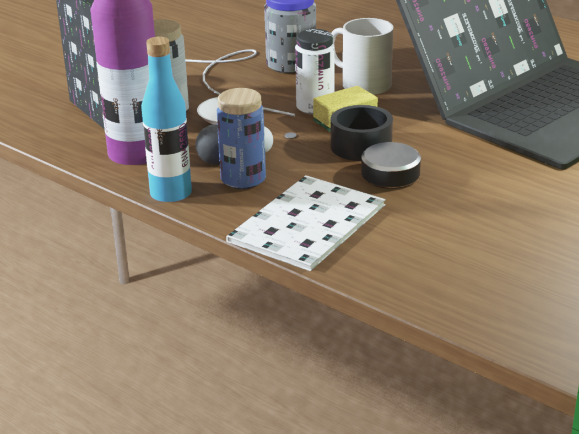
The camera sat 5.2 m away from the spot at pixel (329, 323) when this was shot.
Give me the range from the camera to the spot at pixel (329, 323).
5.2 m
